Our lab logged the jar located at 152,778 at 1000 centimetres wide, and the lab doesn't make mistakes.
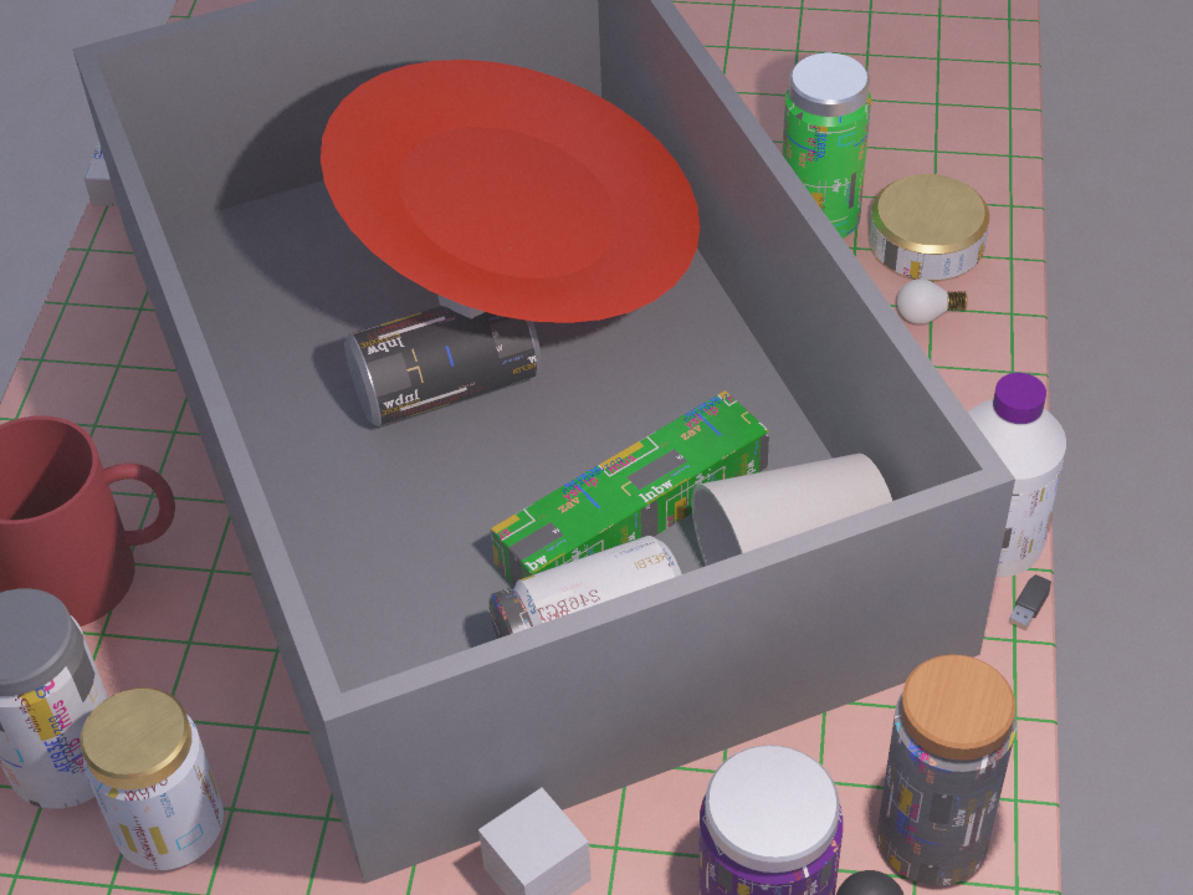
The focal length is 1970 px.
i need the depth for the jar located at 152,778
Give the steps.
1000 centimetres can't be right, so I'll go by the picture.
Real span ≈ 6.3 cm
Opposite edges: (96, 797), (207, 759)
Span in pixels = √((207 − 96)² + (797 − 759)²) = 117 px
Depth = focal length × real span ÷ span in pixels = 1970 × 6.3 ÷ 117 = 106.1 cm
